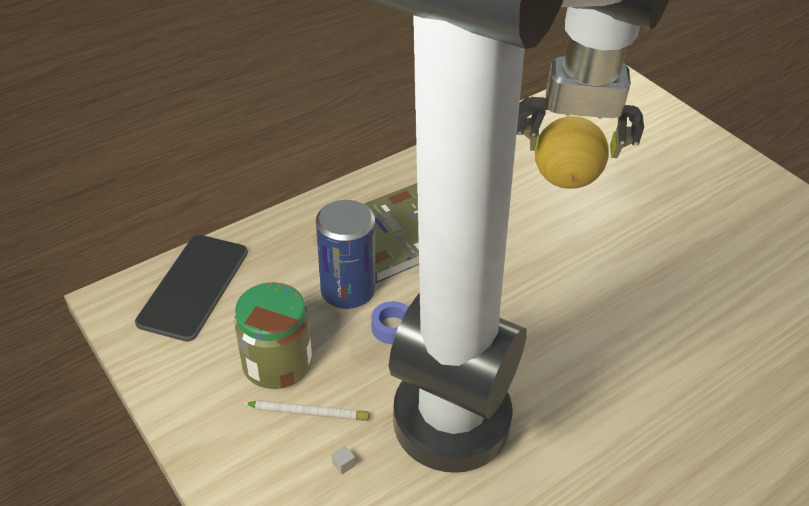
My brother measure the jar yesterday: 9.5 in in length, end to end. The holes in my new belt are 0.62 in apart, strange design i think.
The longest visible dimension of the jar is 9.5 in.
